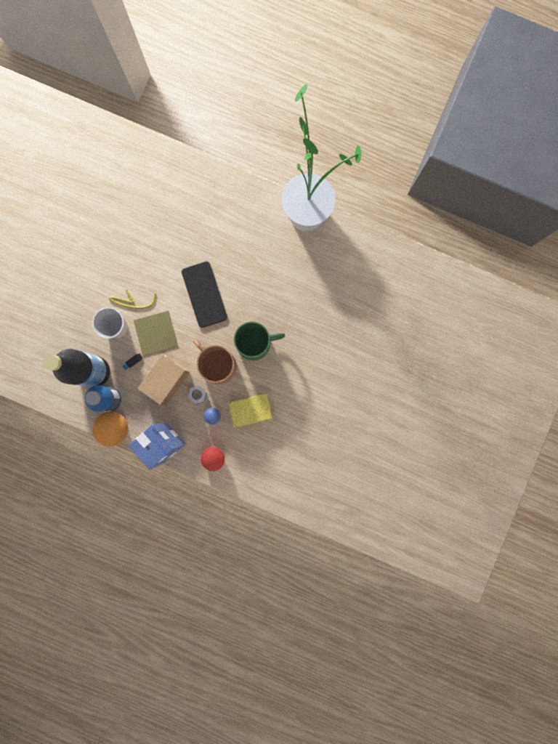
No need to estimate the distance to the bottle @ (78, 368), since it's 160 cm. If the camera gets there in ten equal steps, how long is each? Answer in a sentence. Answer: That comes to 16 cm.
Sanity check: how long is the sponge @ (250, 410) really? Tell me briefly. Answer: 11 cm.
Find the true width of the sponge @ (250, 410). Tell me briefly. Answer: 7 cm wide.
